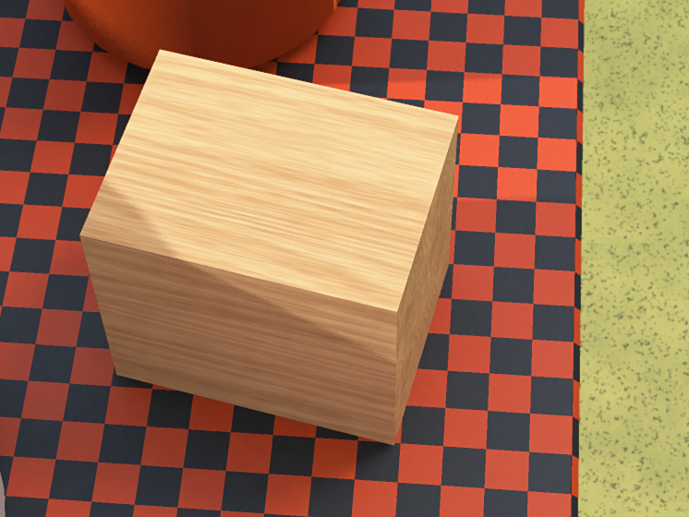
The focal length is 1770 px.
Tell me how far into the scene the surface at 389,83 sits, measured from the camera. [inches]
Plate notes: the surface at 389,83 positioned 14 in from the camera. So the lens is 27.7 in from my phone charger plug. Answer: 14 in
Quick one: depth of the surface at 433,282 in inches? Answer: 12.4 in
